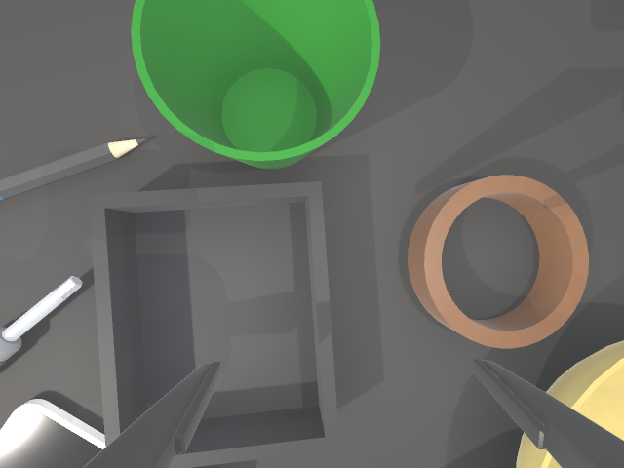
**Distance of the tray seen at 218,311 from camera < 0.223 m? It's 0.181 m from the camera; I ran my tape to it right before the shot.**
yes

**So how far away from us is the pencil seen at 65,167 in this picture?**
about 0.169 m

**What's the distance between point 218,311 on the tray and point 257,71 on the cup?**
about 0.135 m

